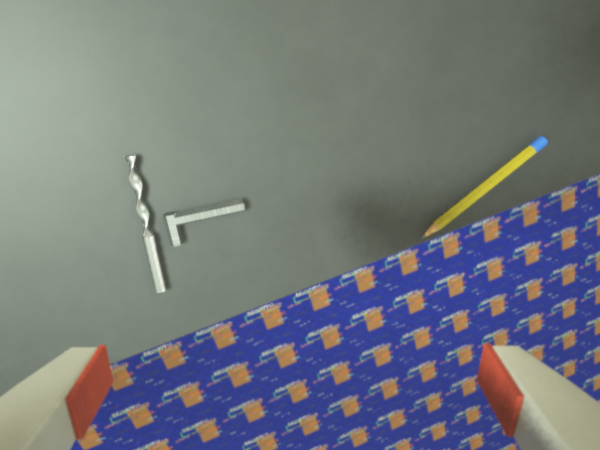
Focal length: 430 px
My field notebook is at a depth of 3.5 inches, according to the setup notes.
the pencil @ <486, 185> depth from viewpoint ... 14 inches
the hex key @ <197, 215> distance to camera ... 11.6 inches
